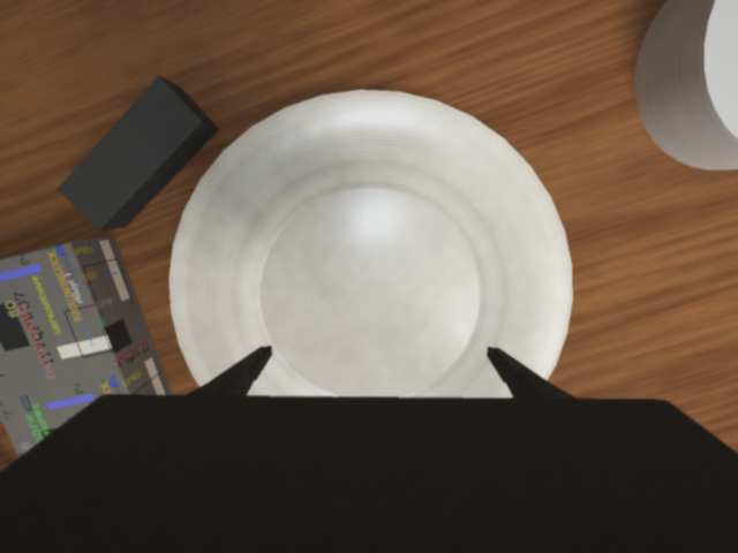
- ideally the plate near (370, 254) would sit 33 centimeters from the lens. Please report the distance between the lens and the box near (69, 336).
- Roughly 22.1 centimeters.
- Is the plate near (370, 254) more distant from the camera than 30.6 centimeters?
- No.
